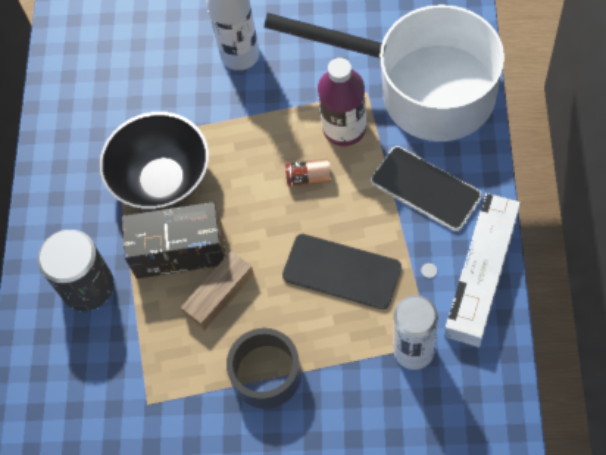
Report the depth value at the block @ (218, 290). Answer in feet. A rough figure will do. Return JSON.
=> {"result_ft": 5}
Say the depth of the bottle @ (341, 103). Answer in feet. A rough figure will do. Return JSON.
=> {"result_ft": 5}
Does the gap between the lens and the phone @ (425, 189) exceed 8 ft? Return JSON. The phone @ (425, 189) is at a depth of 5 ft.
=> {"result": false}
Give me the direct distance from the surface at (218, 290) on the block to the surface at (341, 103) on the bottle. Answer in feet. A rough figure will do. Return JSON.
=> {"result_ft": 1}
